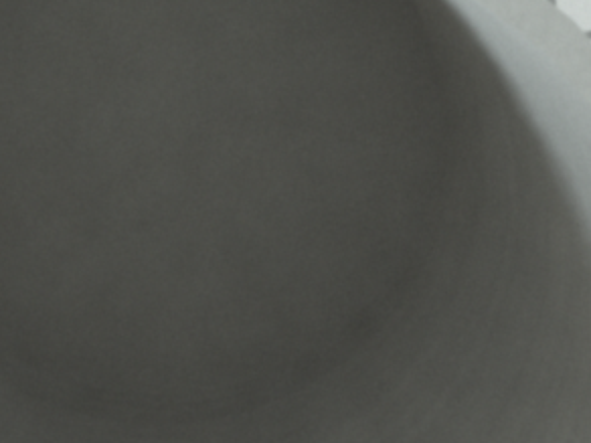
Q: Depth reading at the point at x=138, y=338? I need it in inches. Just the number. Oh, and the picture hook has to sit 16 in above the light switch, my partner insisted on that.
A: 8.5
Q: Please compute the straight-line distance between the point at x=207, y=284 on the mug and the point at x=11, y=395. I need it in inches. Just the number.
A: 1.2
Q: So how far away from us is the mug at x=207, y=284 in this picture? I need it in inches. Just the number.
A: 8.5
